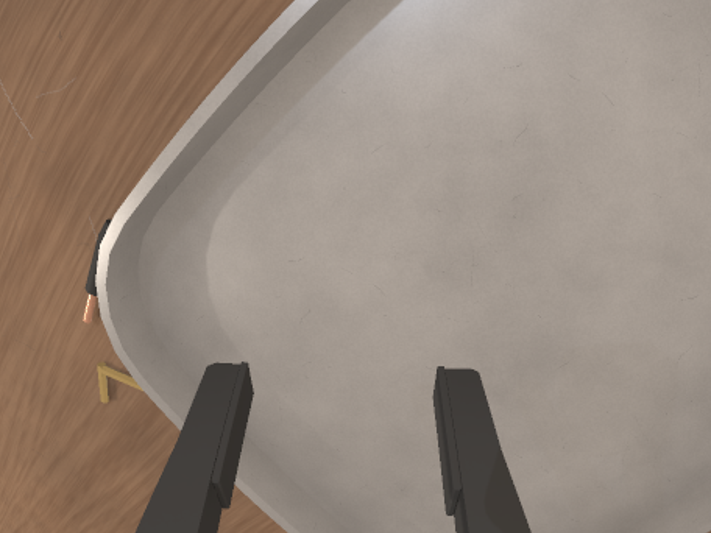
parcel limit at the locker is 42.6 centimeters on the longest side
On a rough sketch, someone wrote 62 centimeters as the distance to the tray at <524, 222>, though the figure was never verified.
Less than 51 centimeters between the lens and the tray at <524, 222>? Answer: yes
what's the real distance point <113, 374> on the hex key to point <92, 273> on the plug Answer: about 5.1 centimeters
